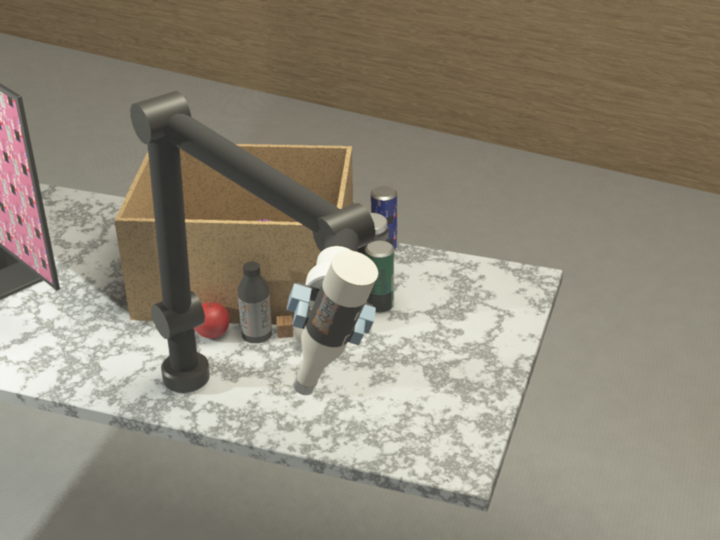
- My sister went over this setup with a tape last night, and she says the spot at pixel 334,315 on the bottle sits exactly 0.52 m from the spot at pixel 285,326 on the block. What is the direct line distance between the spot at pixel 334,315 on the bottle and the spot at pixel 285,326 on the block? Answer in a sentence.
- The spot at pixel 334,315 on the bottle and the spot at pixel 285,326 on the block are 0.52 m apart.
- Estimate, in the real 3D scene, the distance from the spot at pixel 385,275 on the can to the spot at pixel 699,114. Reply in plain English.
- Straight-line distance, the spot at pixel 385,275 on the can to the spot at pixel 699,114: 2.04 m.
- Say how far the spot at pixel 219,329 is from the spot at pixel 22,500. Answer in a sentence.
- As the crow flies, the spot at pixel 219,329 to the spot at pixel 22,500 is 1.05 m.
